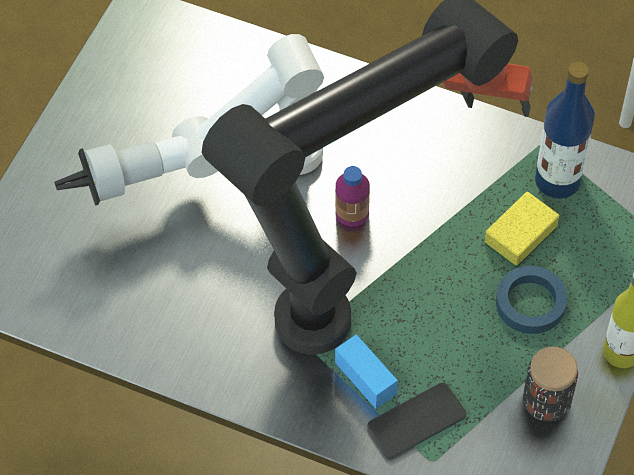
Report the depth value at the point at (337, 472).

~3.73 m

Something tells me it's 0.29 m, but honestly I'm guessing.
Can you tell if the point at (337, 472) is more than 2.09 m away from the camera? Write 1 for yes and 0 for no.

1

